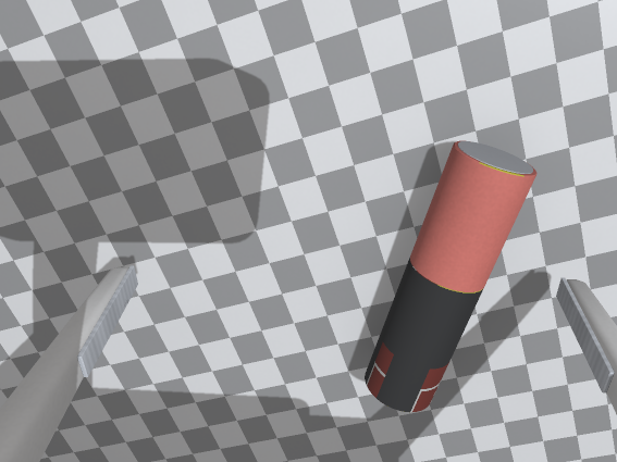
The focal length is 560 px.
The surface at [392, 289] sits 14.2 centimetres from the camera.
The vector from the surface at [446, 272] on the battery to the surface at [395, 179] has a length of 2.6 centimetres.
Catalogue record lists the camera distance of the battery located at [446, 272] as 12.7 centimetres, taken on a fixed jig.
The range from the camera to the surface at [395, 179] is 14 centimetres.
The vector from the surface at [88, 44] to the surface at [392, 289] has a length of 9.8 centimetres.
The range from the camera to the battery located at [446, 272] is 12.7 centimetres.
